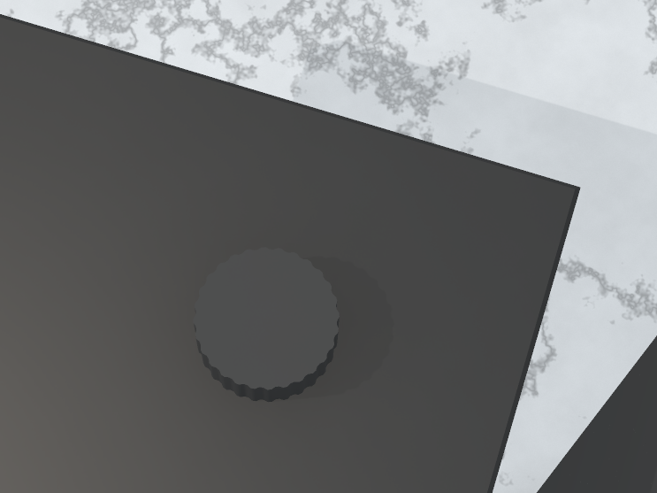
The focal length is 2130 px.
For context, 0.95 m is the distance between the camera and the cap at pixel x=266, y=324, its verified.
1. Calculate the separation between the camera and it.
0.95 m.
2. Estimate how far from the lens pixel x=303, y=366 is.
0.945 m.
